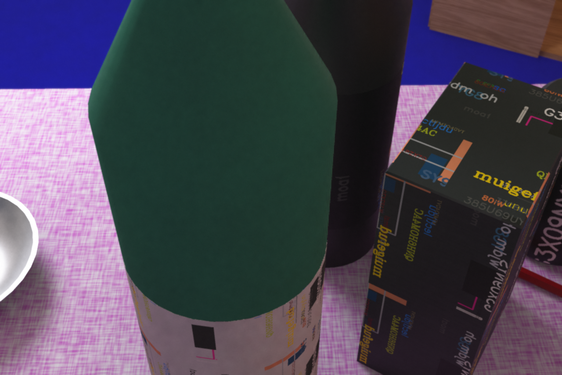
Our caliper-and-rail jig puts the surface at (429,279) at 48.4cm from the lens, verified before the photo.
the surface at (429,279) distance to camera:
48.4cm
